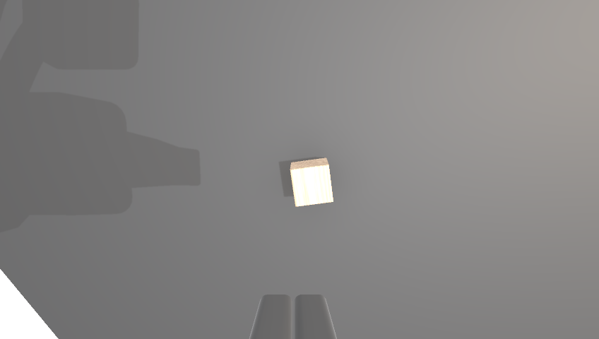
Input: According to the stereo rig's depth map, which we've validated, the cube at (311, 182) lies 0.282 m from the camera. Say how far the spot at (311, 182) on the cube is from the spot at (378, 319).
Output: 0.155 m
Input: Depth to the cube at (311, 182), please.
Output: 0.282 m
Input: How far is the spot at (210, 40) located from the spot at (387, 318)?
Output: 0.287 m
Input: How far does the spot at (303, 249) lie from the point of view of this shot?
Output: 0.326 m
